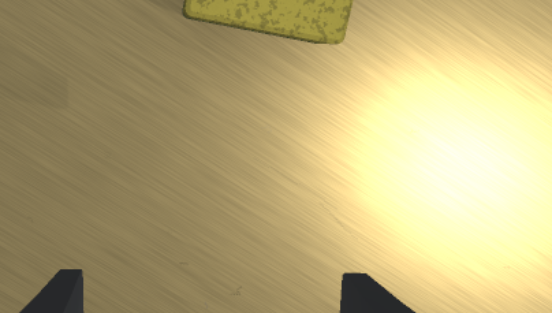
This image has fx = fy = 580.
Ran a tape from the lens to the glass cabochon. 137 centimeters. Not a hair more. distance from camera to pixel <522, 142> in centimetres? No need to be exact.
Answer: 32
